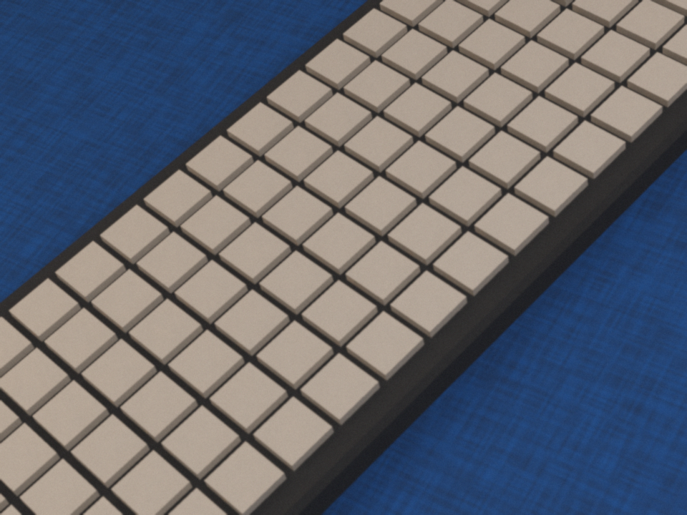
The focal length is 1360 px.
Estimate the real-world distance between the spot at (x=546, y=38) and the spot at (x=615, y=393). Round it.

About 13 centimeters

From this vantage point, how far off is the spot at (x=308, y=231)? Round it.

About 43 centimeters

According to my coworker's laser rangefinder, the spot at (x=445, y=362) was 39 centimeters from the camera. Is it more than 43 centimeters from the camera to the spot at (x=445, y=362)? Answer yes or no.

No

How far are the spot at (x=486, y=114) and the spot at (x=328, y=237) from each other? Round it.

About 7 centimeters

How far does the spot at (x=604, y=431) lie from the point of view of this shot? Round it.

About 38 centimeters

